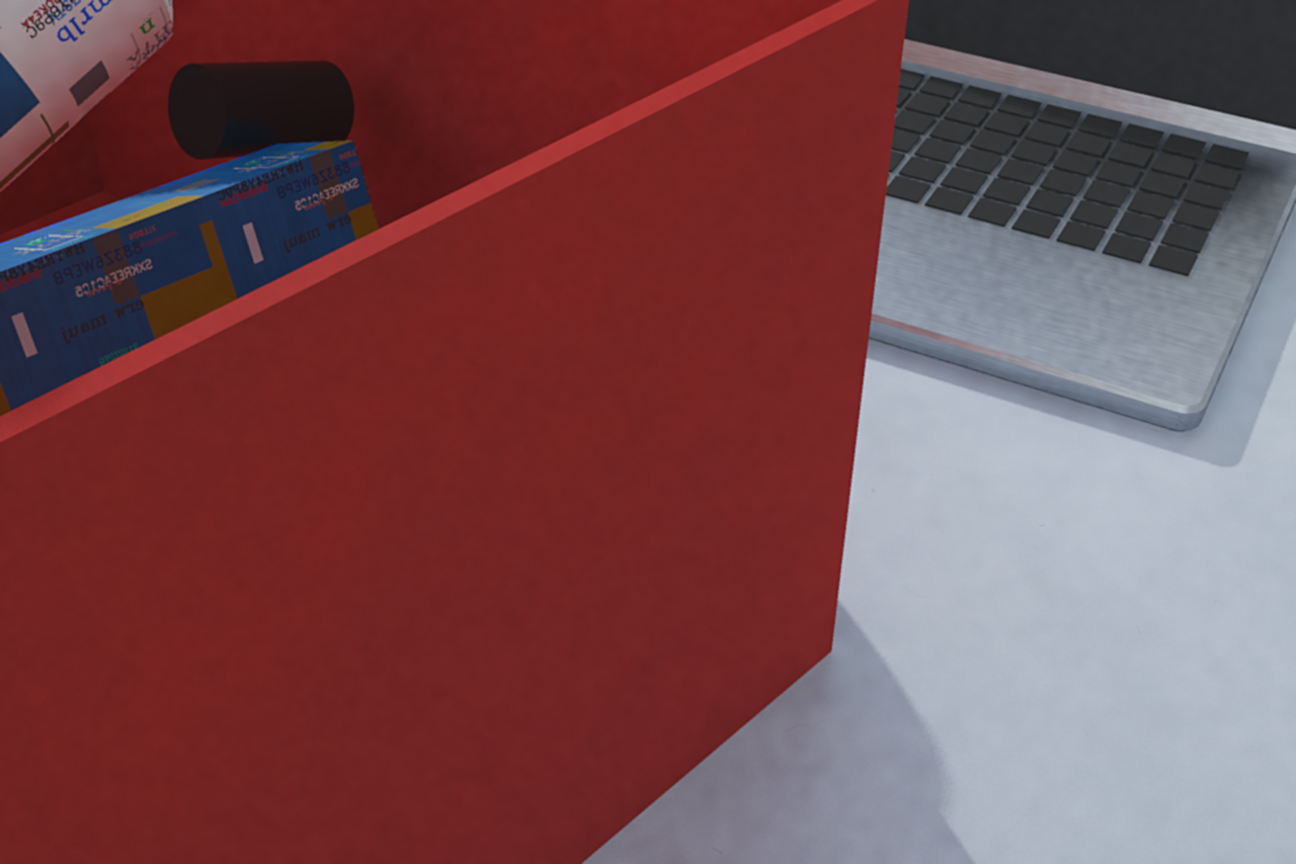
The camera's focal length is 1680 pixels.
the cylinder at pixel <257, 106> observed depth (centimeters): 49
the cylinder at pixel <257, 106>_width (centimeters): 2.6
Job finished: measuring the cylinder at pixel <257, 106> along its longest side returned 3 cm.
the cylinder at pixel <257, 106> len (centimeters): 3
